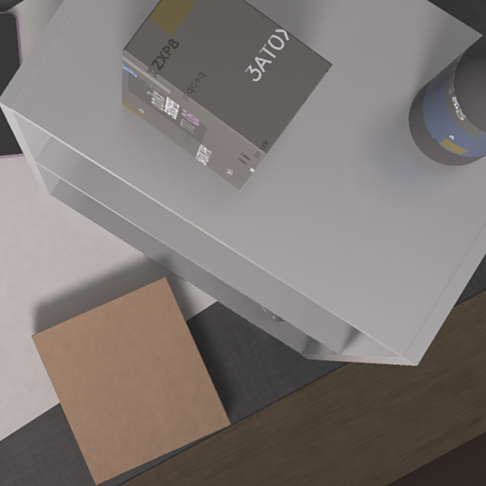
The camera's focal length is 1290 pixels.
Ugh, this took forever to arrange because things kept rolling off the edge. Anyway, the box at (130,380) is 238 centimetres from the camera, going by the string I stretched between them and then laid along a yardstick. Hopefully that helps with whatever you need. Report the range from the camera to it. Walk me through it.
Depth = 238.0 cm (your figure)
There's nothing to calculate: the depth is 238.0 cm.
